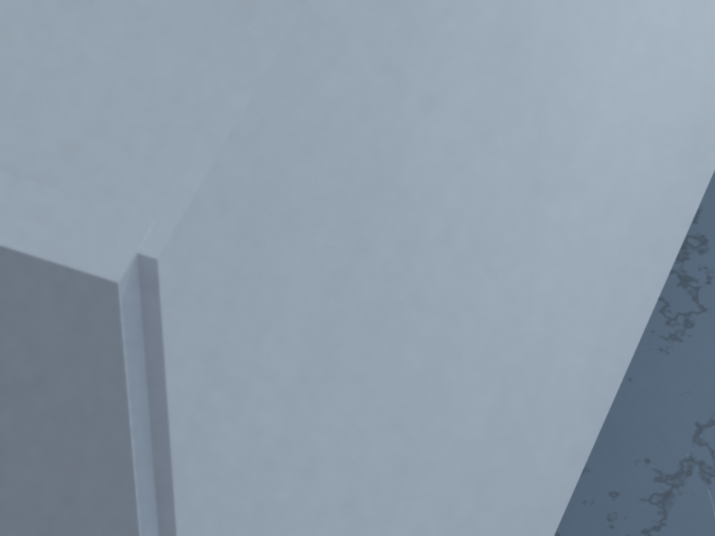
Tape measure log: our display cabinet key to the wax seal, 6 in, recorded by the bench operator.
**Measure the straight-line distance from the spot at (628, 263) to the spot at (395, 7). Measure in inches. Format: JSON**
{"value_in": 13.9}

